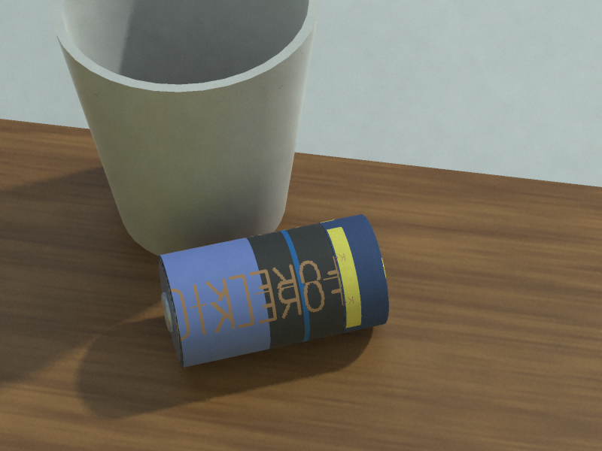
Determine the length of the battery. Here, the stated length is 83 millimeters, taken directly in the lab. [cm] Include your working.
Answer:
Real span ≈ 8.3 cm (as stated)
Answer: 8.3 cm
